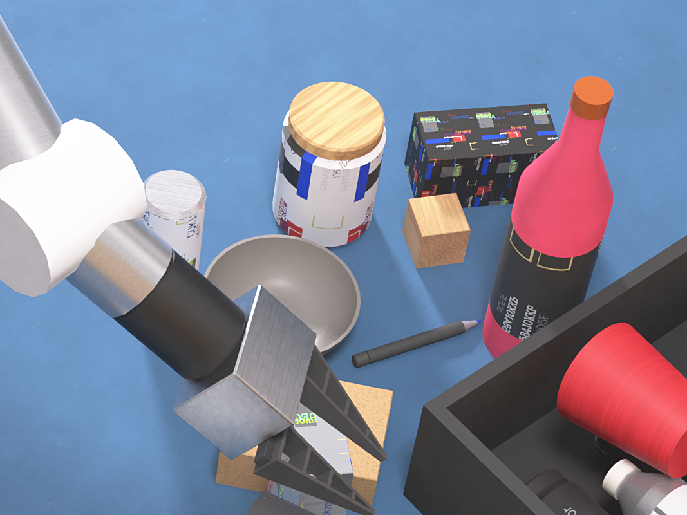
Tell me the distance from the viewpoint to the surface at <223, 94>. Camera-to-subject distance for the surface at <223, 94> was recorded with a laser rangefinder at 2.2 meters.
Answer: 2.2 meters
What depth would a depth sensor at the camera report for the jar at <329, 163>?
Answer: 2 meters
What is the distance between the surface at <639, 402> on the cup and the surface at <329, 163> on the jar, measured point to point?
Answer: 0.3 meters
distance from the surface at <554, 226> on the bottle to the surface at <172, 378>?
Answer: 0.3 meters
